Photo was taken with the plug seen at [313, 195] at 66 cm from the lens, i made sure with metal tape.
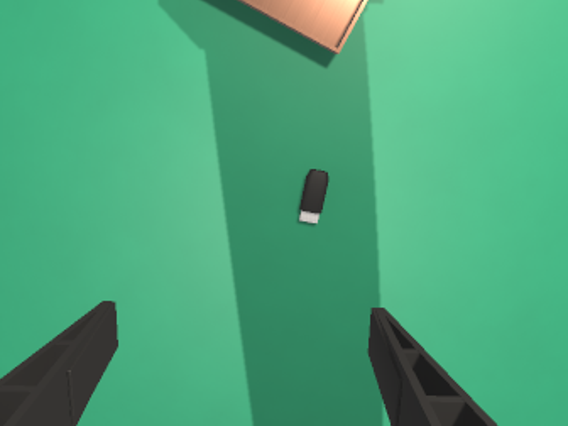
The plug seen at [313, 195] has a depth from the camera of 66 cm.
